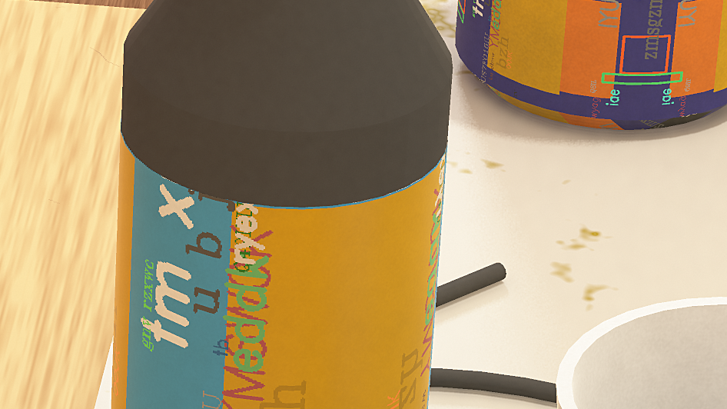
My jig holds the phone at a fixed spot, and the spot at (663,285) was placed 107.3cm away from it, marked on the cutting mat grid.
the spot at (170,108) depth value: 88cm
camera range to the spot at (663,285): 107.3cm
